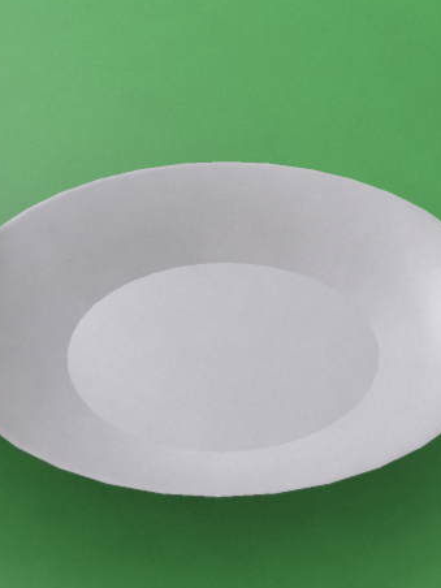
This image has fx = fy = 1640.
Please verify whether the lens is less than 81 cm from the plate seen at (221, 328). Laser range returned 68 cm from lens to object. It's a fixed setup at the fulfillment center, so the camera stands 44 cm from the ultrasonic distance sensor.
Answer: yes
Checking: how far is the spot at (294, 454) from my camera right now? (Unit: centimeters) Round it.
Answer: 60 cm
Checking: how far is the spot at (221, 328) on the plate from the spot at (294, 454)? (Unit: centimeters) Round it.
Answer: 9 cm
